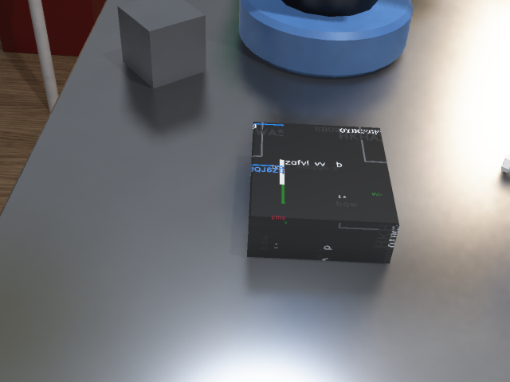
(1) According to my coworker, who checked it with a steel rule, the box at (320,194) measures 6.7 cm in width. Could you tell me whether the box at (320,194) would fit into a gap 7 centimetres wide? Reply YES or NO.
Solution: YES
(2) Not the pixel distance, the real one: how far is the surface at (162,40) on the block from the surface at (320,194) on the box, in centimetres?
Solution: It comes to 15.9 centimetres.
